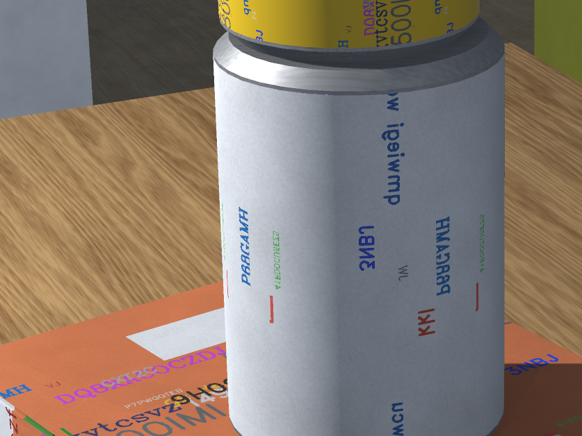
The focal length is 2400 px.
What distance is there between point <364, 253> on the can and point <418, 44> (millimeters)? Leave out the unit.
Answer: 53
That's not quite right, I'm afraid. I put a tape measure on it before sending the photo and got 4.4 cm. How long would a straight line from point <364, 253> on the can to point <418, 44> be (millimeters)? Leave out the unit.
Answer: 44
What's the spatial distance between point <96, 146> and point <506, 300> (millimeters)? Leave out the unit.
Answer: 187
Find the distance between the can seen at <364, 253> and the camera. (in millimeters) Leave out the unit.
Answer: 487
